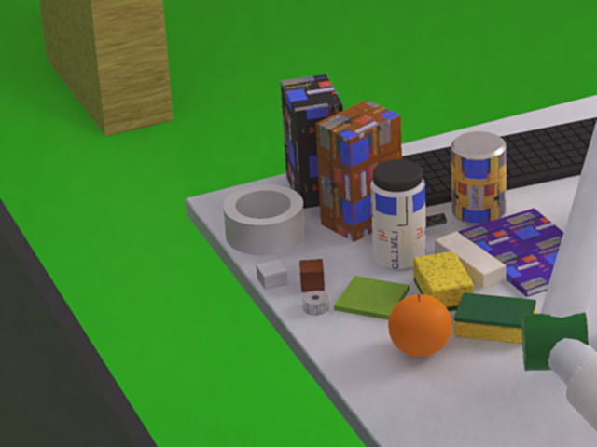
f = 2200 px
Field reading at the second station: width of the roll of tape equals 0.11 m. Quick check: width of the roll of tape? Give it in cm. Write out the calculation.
Real span ≈ 11.0 cm (as stated)
There's nothing to calculate: the width is 11.0 cm.
